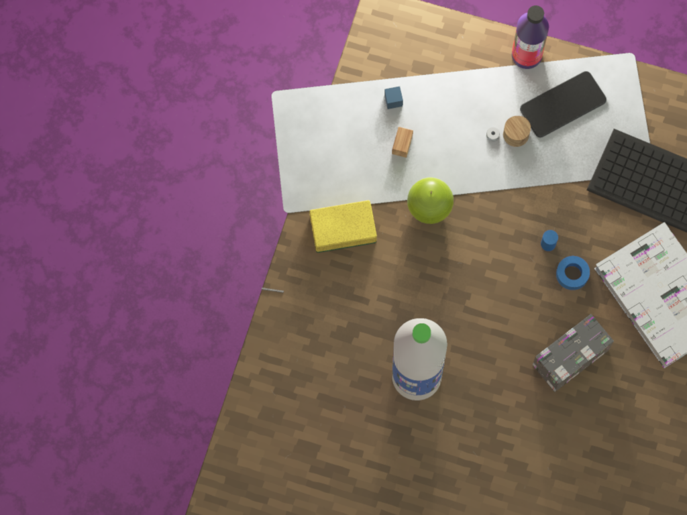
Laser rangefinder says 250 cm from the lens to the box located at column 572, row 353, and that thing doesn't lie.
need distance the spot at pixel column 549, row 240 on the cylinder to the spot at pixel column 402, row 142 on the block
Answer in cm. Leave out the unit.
27
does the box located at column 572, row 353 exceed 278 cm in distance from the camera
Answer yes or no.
No.
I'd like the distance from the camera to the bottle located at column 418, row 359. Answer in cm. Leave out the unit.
234
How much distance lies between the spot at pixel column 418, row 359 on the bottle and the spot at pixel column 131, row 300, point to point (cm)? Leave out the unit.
109
